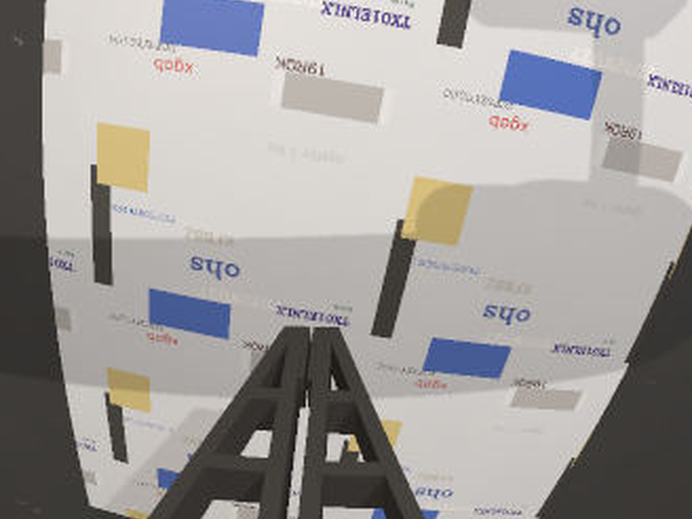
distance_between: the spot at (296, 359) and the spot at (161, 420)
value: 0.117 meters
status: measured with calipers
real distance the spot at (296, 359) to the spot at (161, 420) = 0.117 meters
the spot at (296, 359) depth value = 0.124 meters
